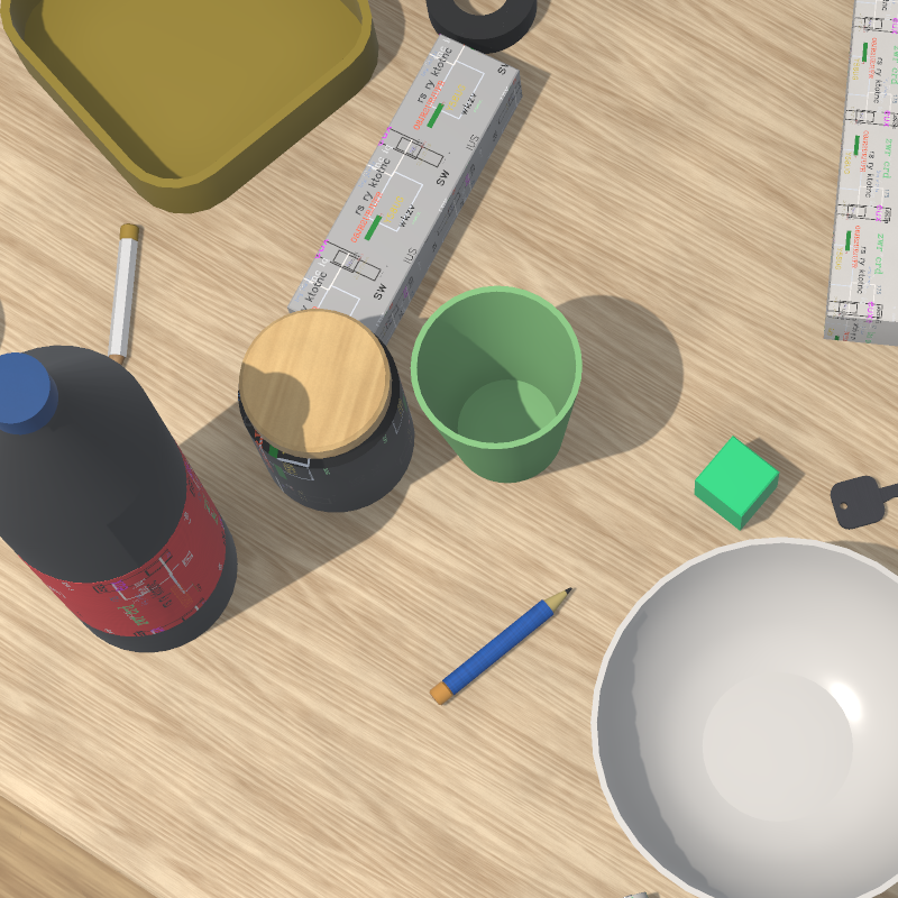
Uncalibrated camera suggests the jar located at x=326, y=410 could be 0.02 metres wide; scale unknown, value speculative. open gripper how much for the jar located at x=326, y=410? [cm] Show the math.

Distance ≈ 130.4 cm
Edges: (256, 445), (397, 374)
Size in the image = √((397 - 256)² + (445 - 374)²) = 158 px
Focal length ≈ 2700 px
Physical size = distance · size in the image / focal length = 130.4 · 158 / 2700 = 7.6 cm
